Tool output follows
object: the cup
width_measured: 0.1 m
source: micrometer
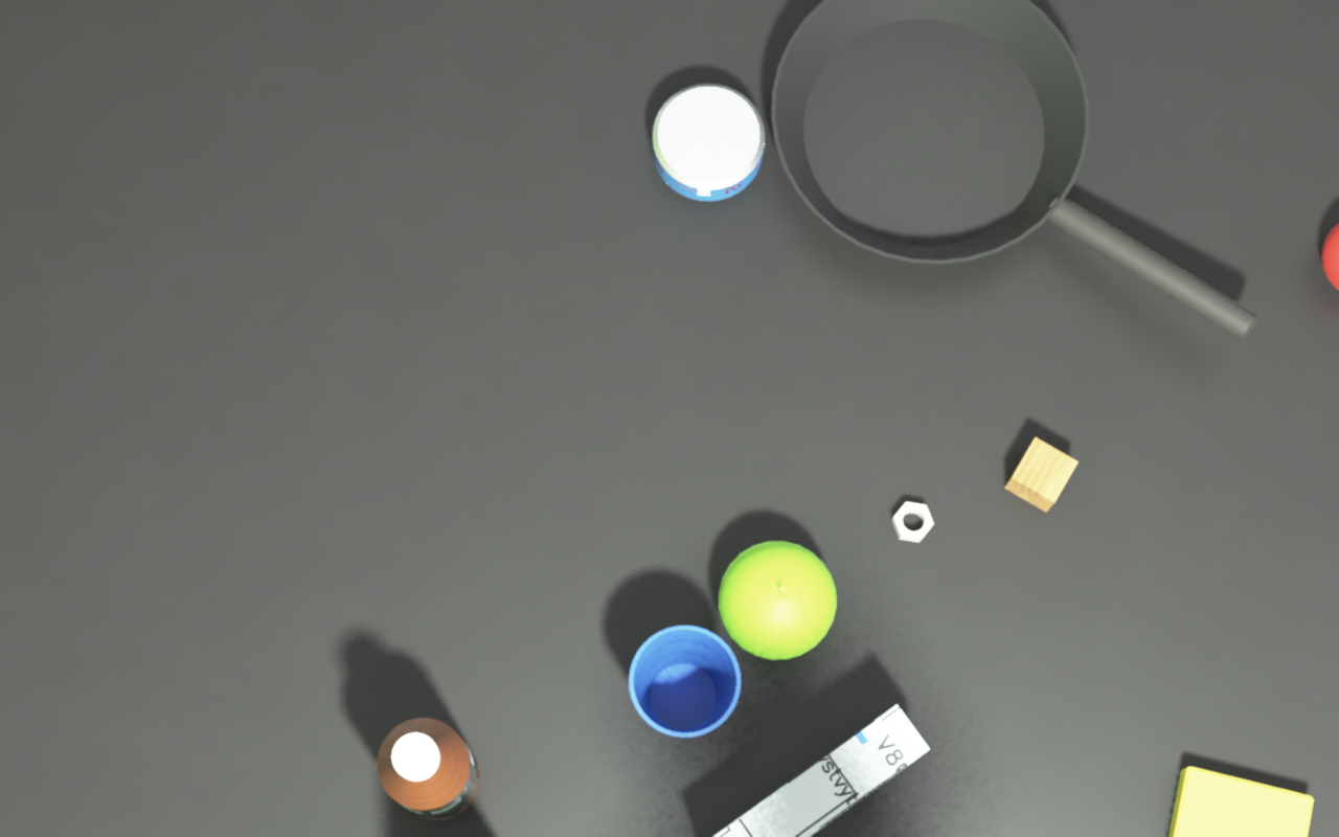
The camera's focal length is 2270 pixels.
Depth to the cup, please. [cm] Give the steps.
Physical size ≈ 10.0 cm (given)
Endpoints: (629, 681), (740, 681)
Size in pixels = 740 - 629 = 111 px
Distance = focal length * physical size / size in pixels = 2270 * 10.0 / 111 = 204.5 cm
